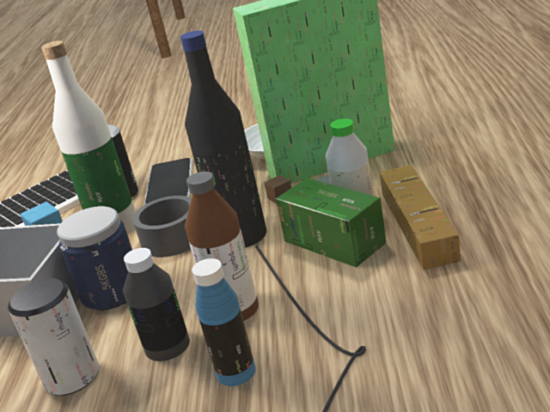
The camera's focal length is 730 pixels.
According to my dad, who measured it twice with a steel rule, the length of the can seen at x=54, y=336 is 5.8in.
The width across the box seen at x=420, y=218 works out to 2.5in.
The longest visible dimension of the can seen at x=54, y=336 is 5.8in.
